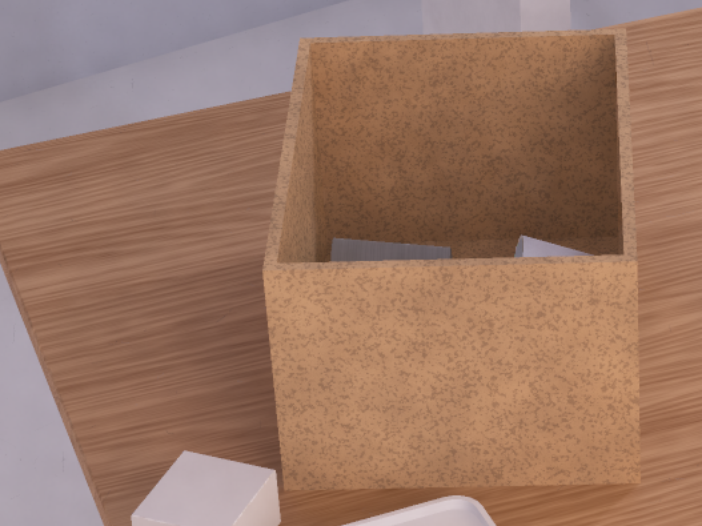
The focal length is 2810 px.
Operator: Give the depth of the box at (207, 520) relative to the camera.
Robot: approximately 226 centimeters
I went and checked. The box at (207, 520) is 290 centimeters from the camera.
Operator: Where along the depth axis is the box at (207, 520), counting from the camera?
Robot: 290 centimeters
